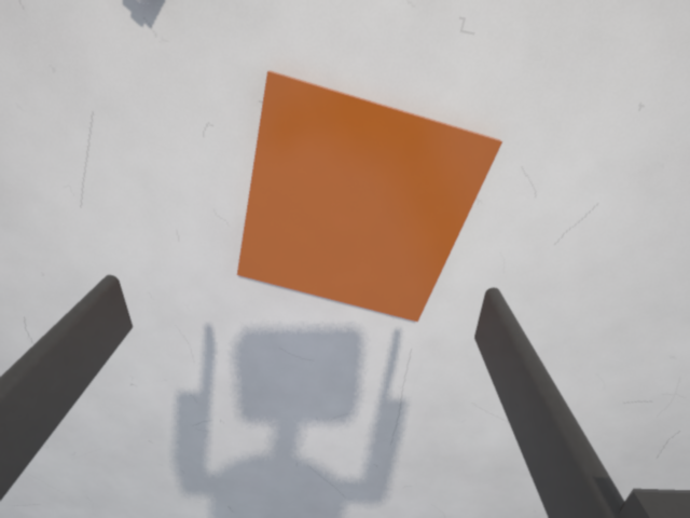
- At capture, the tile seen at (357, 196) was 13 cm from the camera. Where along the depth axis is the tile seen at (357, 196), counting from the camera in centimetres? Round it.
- 13 cm
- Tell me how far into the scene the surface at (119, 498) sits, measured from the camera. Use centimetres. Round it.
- 24 cm
